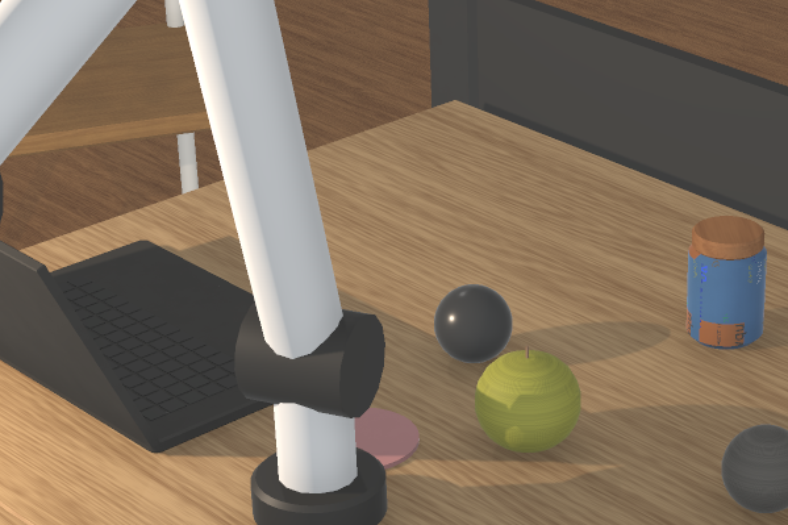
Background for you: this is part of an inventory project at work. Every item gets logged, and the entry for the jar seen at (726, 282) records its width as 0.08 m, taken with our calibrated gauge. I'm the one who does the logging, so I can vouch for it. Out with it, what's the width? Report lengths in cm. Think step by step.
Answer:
Real size = 8.0 cm, as given
There's nothing to calculate: the width is 8.0 cm.
